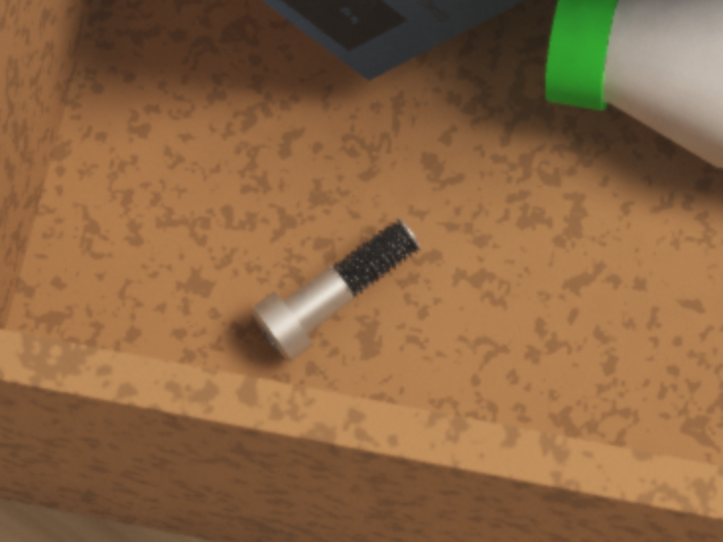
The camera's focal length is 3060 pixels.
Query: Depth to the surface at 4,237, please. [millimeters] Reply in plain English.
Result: About 714 mm.
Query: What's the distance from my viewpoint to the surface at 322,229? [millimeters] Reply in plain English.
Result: About 727 mm.
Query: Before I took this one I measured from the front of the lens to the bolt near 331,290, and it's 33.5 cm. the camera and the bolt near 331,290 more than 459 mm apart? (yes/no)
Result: No
